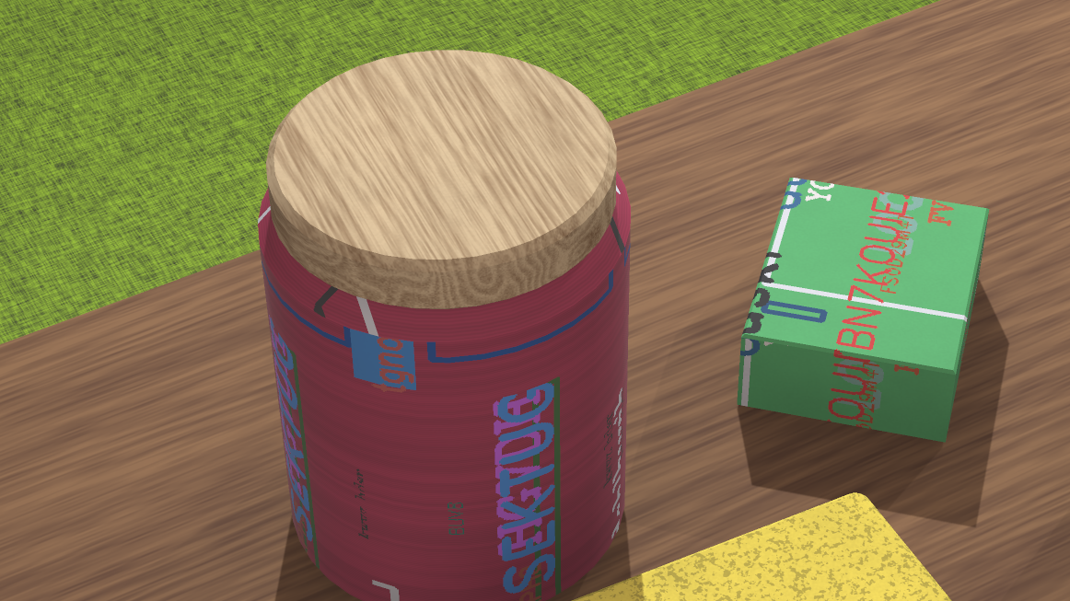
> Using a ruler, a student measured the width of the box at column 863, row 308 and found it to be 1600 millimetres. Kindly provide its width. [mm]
That 1600 millimetres doesn't fit this picture. I'd estimate 59 millimetres.
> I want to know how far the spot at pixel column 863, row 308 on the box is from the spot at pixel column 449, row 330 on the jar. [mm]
162 millimetres
